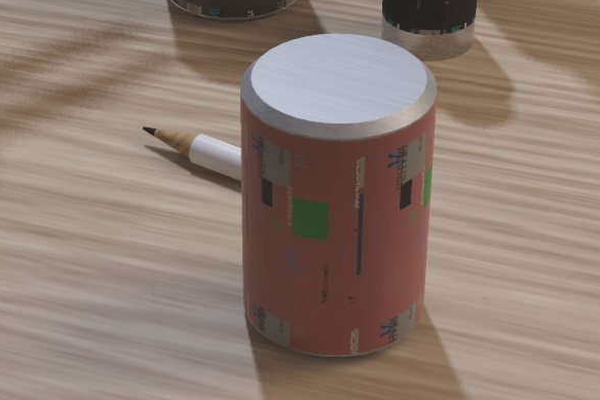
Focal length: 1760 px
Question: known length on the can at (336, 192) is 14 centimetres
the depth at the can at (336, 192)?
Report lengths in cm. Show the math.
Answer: Real size: about 14.0 cm, as given
Opposite edges: (338, 34), (338, 357)
Apparent size = 357 - 34 = 323 px
Depth = focal length * real size / apparent size = 1760 * 14.0 / 323 = 76.3 cm
